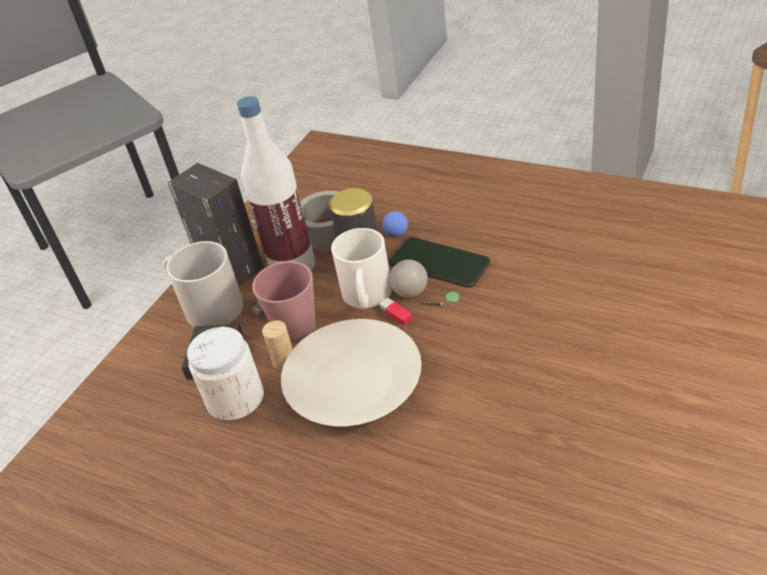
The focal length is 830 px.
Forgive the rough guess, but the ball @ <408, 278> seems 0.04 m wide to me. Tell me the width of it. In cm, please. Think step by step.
Depth: about 123.0 cm
Edges: (390, 278), (427, 278)
Apparent size = 427 - 390 = 37 px
Actual size = depth * apparent size / focal length = 123.0 * 37 / 830 = 5.5 cm
